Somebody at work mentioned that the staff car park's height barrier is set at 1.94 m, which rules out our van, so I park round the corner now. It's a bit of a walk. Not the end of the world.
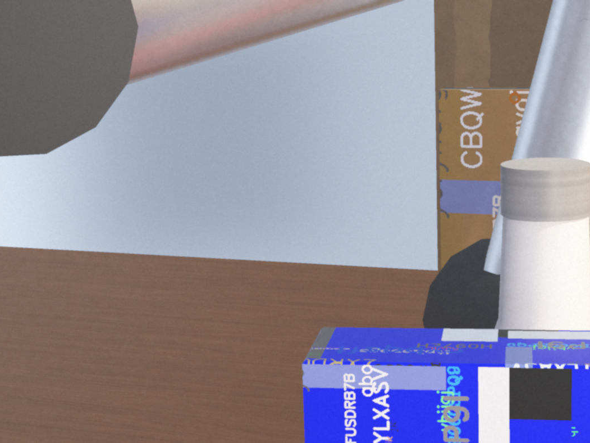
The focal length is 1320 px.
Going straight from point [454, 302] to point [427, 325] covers 0.04 m.
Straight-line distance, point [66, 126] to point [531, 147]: 0.27 m.
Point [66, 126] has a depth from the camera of 0.43 m.
